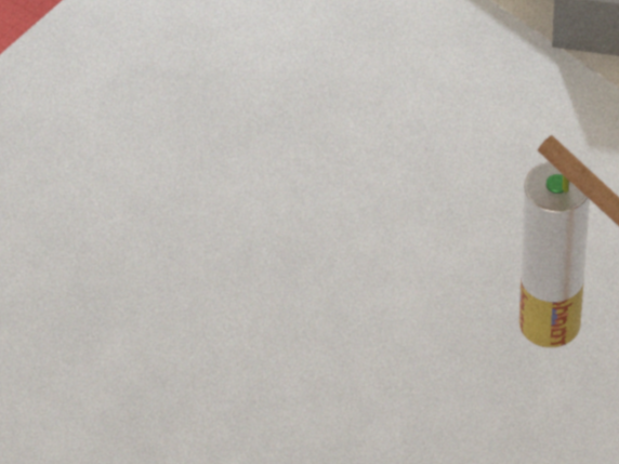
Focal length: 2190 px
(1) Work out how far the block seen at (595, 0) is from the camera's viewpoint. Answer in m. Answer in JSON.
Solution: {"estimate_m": 0.947}
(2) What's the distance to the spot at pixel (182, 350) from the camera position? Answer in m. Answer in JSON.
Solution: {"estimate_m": 0.889}
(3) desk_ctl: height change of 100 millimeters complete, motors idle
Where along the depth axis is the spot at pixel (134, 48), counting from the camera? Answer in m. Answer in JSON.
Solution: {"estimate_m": 0.992}
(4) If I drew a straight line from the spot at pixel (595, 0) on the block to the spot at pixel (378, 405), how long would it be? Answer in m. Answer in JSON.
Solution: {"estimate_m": 0.211}
